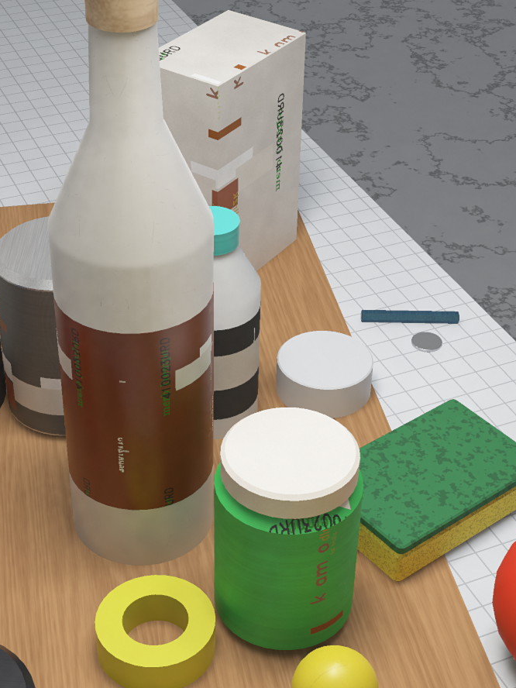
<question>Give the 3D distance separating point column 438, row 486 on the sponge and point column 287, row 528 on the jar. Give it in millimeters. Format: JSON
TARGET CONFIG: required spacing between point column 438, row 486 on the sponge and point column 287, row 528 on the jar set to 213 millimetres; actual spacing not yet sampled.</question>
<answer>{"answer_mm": 139}</answer>
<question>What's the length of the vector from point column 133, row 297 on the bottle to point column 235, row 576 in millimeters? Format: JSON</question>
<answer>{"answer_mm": 141}</answer>
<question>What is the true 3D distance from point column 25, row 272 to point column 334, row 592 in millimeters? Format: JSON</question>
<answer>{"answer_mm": 239}</answer>
